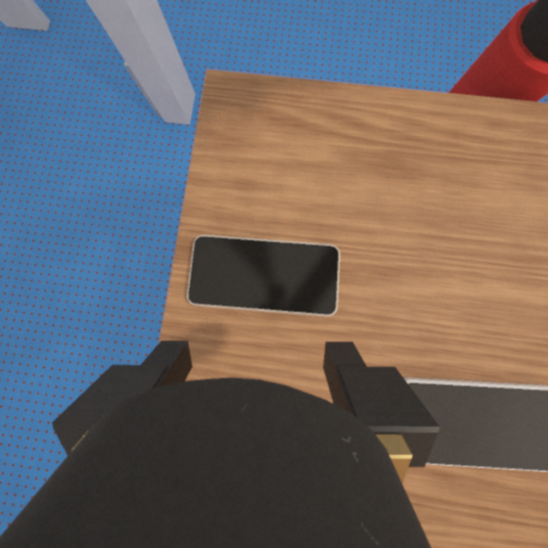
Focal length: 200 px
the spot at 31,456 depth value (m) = 1.018
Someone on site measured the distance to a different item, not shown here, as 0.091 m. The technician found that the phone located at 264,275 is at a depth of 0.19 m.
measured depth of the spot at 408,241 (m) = 0.2
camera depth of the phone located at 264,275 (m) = 0.19
